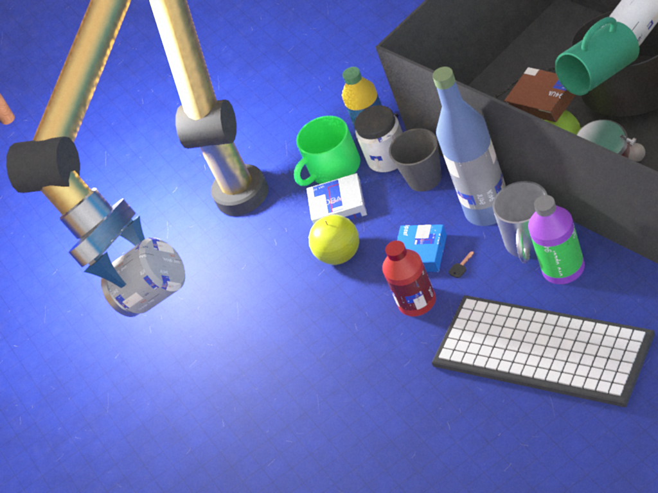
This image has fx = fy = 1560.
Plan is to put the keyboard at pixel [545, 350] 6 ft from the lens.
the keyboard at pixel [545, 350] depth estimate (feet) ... 7
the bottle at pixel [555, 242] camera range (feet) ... 7
